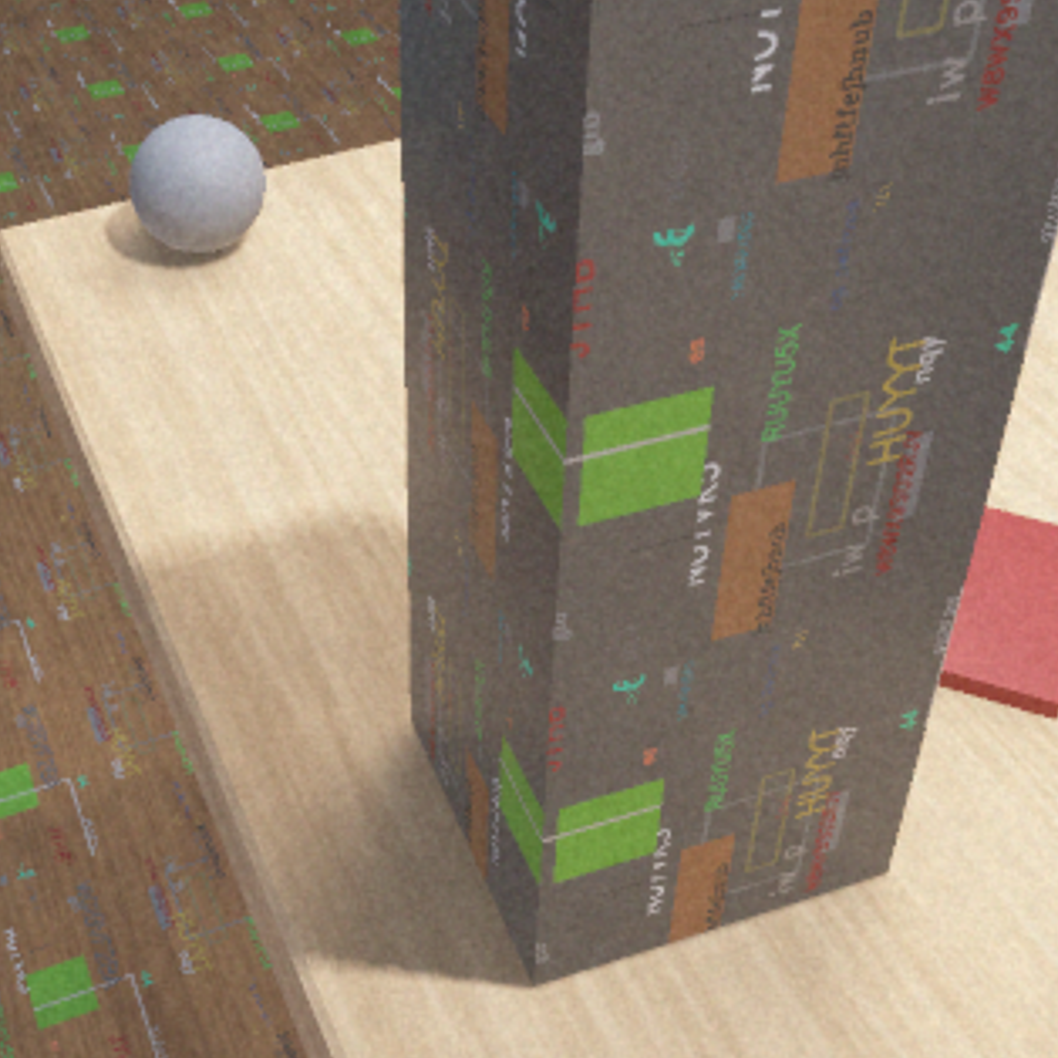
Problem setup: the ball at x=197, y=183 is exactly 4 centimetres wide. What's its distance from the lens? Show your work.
True size ~ 4.0 cm (as stated)
Edges: (149, 136), (245, 231)
Size in pixels = sqrt((245 - 149)**2 + (231 - 136)**2) = 135 px
Focal length ~ 1650 px
Distance = focal length * true size / size in pixels = 1650 * 4.0 / 135 = 48.9 cm
